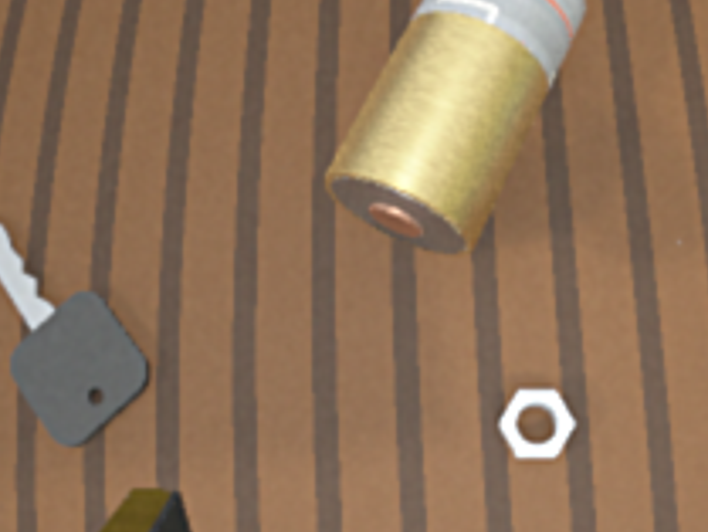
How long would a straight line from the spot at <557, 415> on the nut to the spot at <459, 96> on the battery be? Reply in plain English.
Going straight from the spot at <557, 415> on the nut to the spot at <459, 96> on the battery covers 66 mm.
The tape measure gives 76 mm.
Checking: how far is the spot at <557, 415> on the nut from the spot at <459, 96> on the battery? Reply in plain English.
The 3D distance between the spot at <557, 415> on the nut and the spot at <459, 96> on the battery comes to 76 mm.
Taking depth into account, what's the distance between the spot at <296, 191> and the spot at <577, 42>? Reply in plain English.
A straight line from the spot at <296, 191> to the spot at <577, 42> would be 87 mm long.
